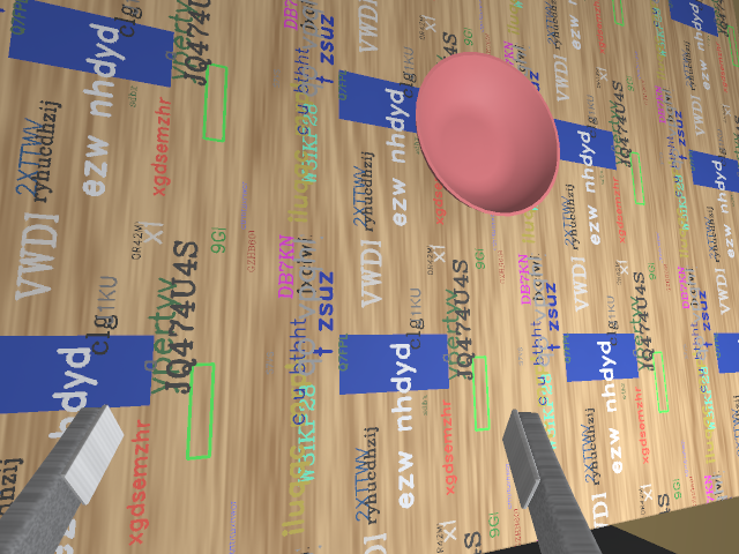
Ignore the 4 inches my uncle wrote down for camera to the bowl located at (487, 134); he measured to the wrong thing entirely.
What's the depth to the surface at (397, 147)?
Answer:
Around 14.8 inches.
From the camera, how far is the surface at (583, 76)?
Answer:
I'd say 18.9 inches.
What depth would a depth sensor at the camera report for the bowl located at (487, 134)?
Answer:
Around 16.2 inches.
